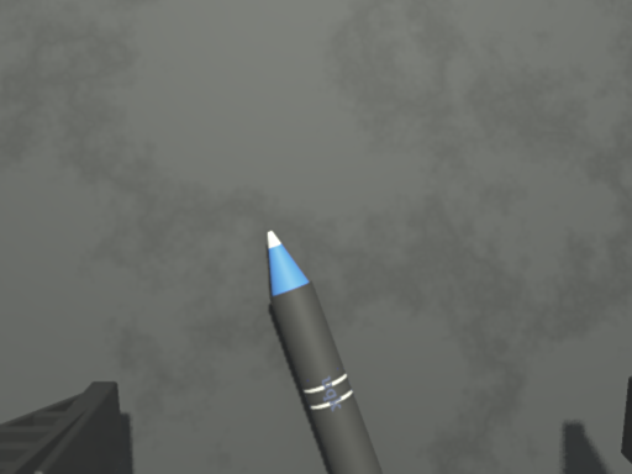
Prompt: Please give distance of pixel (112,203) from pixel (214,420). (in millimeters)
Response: I'd say 58 mm.

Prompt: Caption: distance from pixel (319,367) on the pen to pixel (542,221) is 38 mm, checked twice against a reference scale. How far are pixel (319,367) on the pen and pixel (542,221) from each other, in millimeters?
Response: No need to estimate: it's 38 mm.

